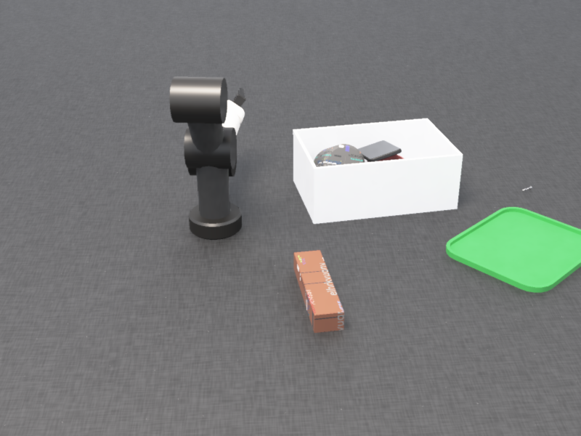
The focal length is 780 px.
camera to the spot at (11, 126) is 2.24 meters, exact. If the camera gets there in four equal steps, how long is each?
That would be 0.56 meters.
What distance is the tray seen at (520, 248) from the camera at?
Along the camera's viewing axis, the tray seen at (520, 248) is 1.61 meters out.
